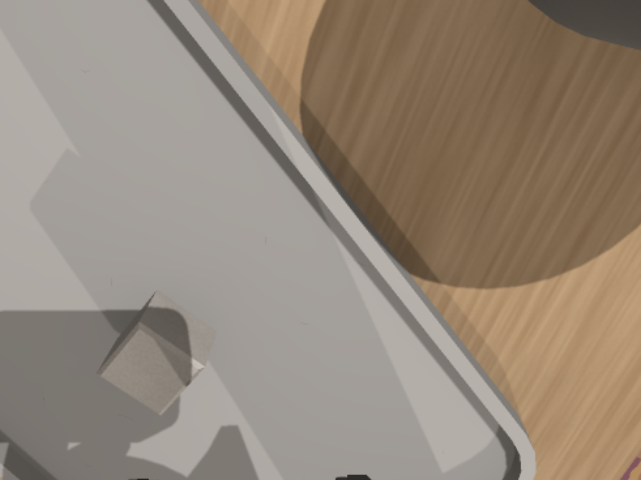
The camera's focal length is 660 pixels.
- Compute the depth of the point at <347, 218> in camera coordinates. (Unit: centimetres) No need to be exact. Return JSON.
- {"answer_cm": 17}
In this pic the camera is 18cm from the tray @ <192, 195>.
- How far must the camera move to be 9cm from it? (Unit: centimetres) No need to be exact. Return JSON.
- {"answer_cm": 9}
